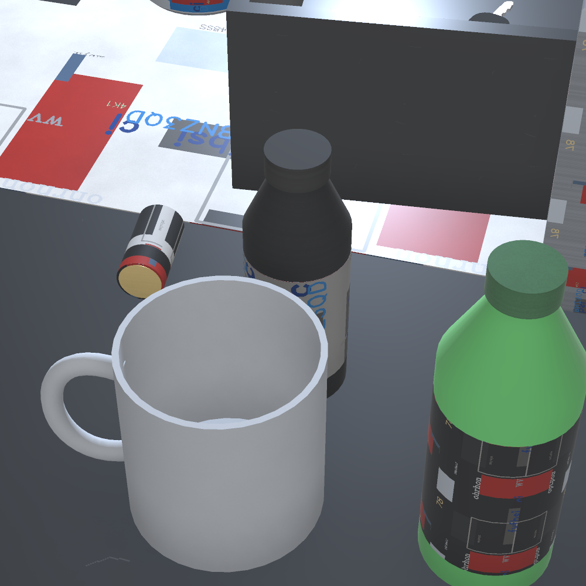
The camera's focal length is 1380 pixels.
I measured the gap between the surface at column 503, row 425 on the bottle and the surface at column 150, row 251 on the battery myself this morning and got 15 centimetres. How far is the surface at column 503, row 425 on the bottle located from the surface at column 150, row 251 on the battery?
15 centimetres.
